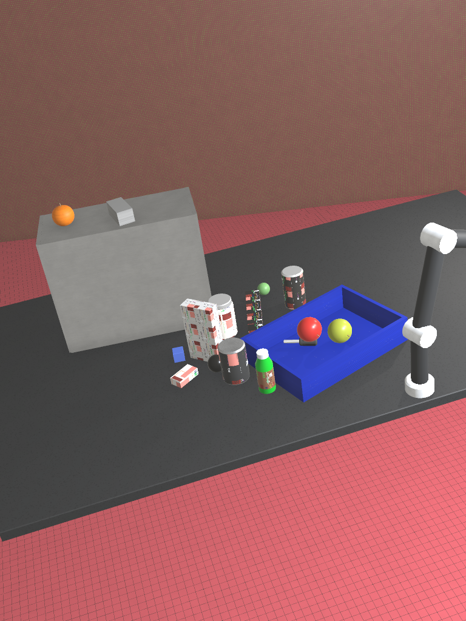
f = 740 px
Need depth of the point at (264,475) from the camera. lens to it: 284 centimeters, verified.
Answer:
284 centimeters
